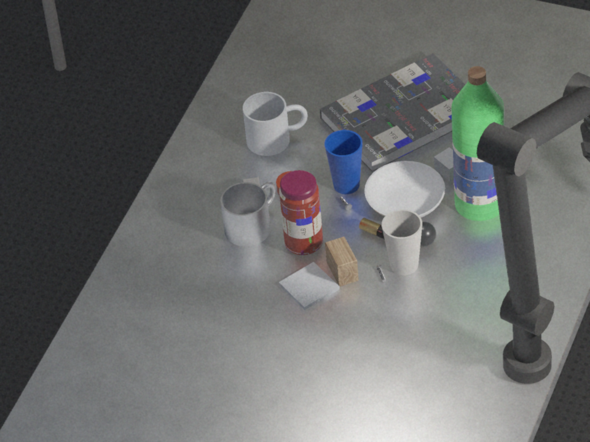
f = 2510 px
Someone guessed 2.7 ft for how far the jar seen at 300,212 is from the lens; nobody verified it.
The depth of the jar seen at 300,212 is 13.9 ft.
